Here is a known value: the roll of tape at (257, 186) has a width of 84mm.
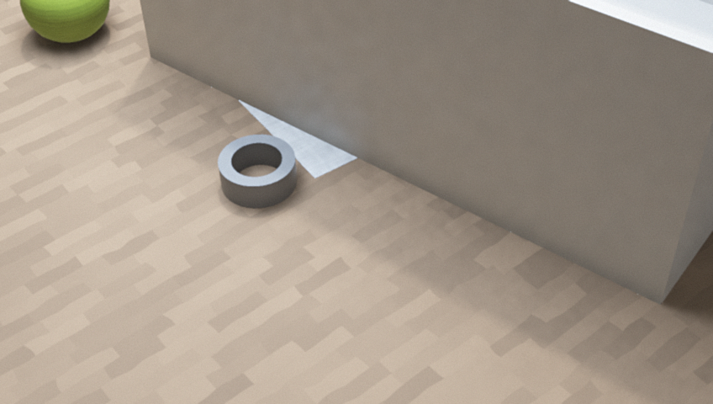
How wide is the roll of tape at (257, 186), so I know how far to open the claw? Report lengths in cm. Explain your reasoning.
True size = 8.4 cm (given)
So the width is 8.4 cm.
